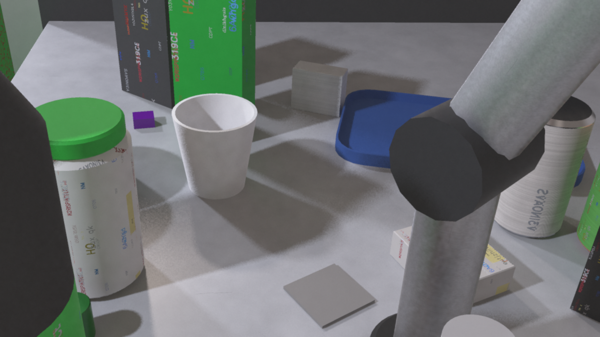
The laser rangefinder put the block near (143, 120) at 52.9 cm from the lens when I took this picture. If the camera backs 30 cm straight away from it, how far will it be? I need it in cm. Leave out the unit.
82.9
